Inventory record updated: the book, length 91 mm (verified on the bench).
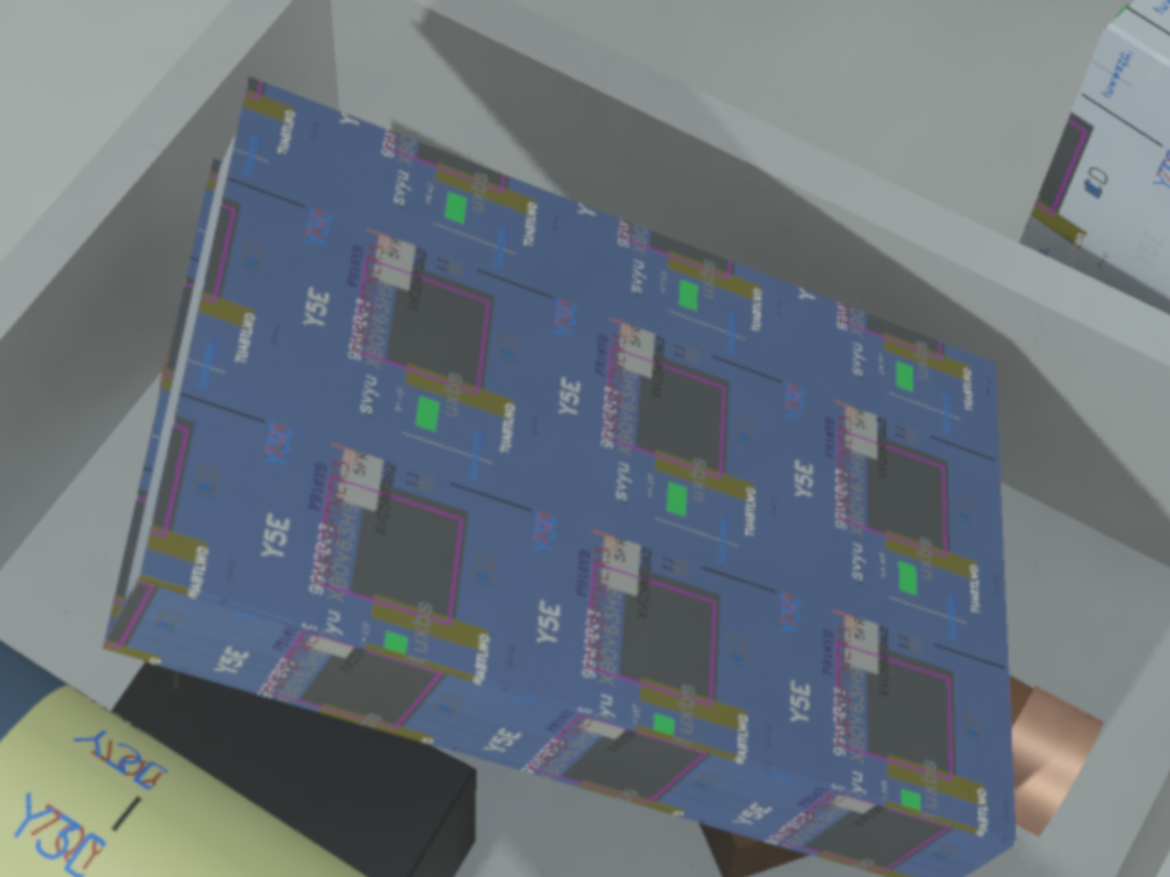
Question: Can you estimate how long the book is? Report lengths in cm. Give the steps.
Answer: Physical size ~ 9.1 cm (as stated)
There's nothing to calculate: the length is 9.1 cm.
